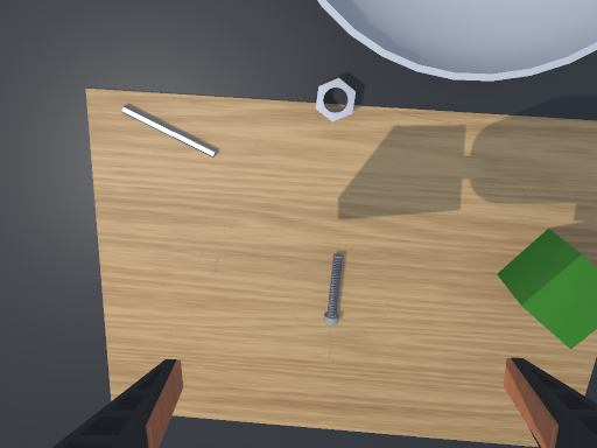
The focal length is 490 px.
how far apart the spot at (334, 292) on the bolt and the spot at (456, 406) Just about 4.6 inches.
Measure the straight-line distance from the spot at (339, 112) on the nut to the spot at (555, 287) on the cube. I'd say 5.6 inches.
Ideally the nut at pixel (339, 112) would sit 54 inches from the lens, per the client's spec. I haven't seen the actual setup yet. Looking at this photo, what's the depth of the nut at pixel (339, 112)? The nut at pixel (339, 112) sits about 10 inches away.
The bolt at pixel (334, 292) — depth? Close to 11.5 inches.
